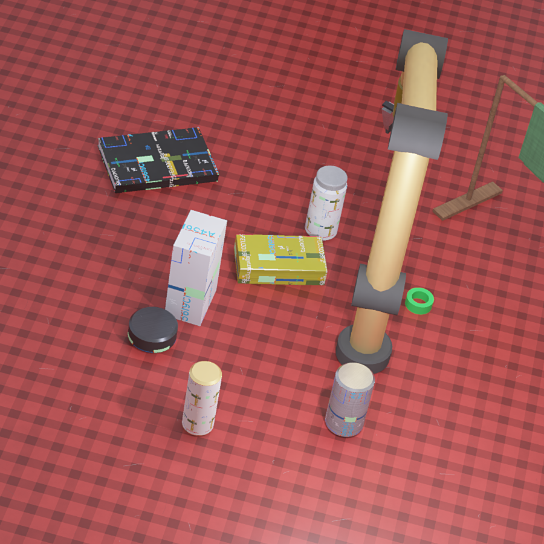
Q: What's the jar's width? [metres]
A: 0.06 m, roughly.
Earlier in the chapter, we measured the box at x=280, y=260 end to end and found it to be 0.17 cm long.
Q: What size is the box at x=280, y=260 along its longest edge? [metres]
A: I think there's been a mix-up: it looks like 0.17 m, not 0.17 cm.
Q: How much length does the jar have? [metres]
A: I'd say 0.14 m.
